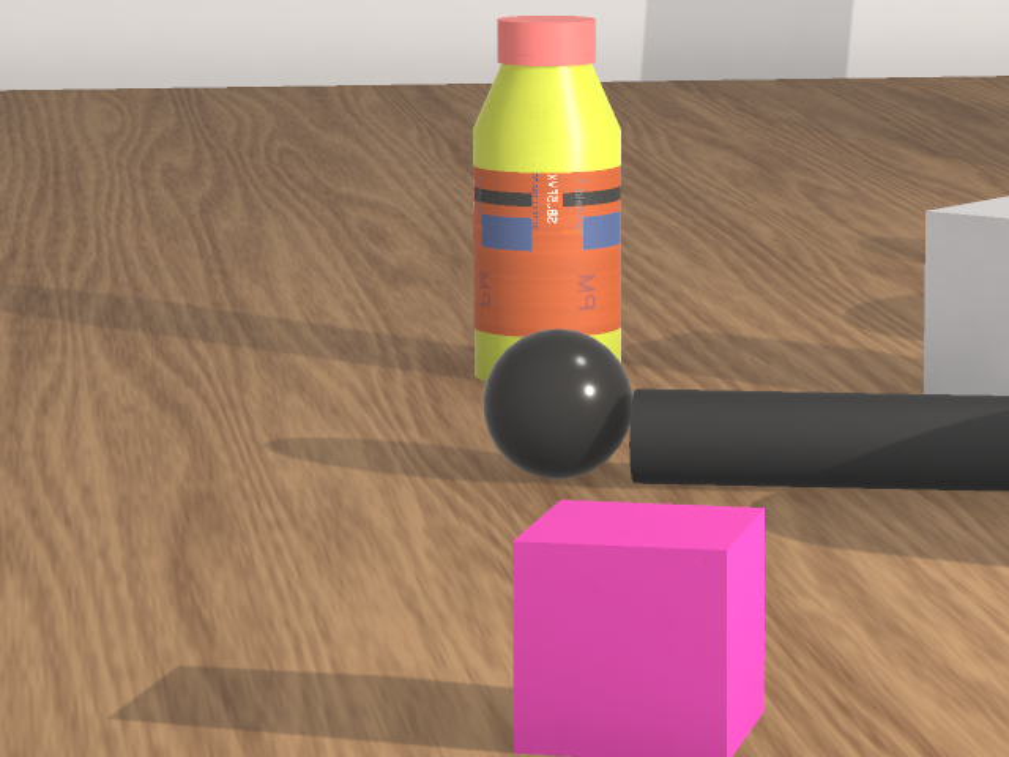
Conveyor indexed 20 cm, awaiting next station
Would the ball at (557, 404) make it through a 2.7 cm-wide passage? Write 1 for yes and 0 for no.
0
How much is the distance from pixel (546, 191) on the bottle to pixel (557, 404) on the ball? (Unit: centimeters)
16.9 cm
